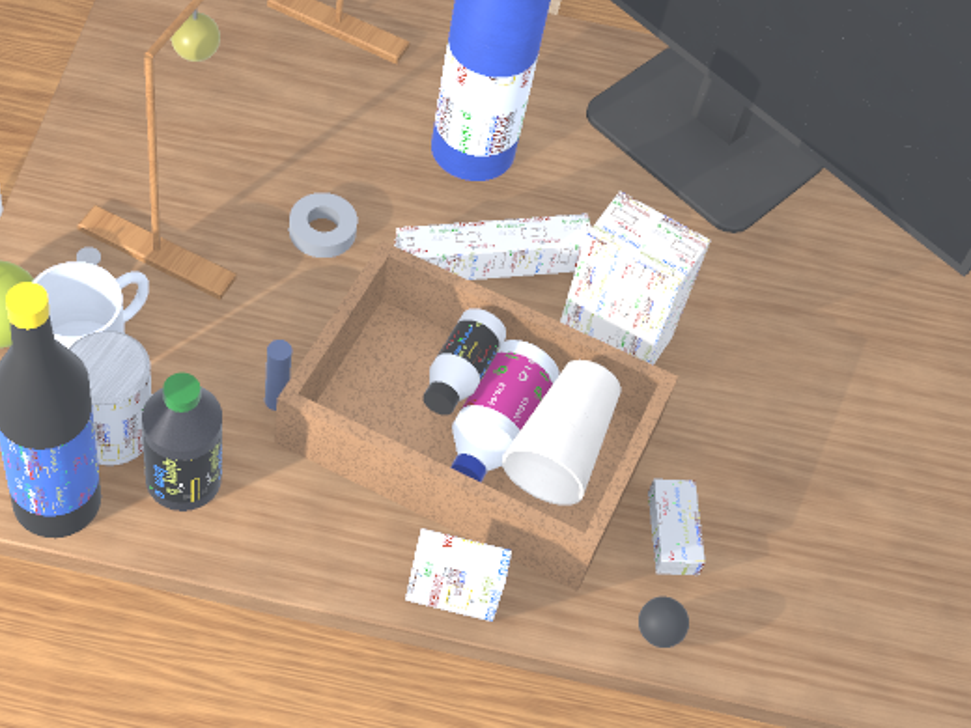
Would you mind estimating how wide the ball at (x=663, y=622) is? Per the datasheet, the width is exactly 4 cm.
The span of the ball at (x=663, y=622) from edge to edge is 4 cm.
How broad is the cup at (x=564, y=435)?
The cup at (x=564, y=435) has a width of 6 cm.
